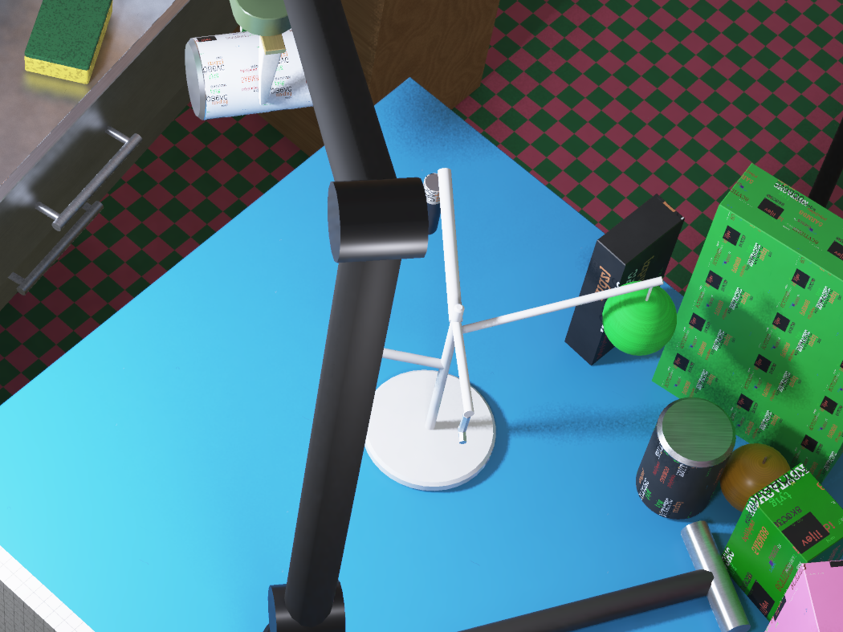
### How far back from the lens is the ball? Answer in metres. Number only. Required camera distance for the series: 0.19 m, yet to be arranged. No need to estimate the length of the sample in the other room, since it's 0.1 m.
2.23

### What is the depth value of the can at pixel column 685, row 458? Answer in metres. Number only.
2.3

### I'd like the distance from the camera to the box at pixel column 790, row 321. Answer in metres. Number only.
2.28

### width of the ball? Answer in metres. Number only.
0.07

